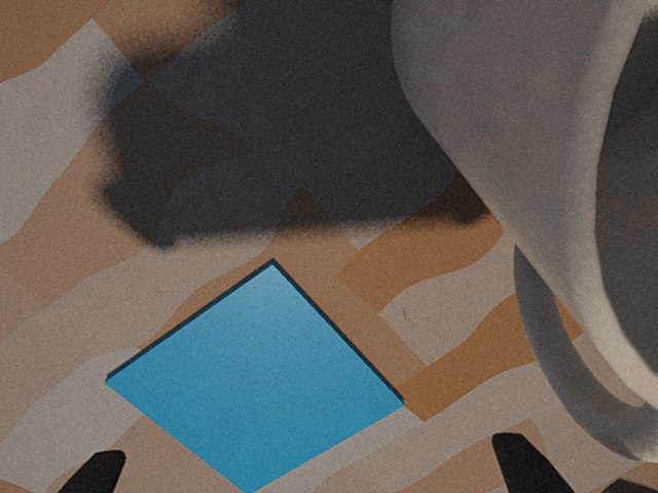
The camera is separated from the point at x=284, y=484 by 0.23 meters.
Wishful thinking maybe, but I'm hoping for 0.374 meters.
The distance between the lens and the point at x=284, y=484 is 0.23 meters.
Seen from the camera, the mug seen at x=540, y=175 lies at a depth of 0.056 meters.
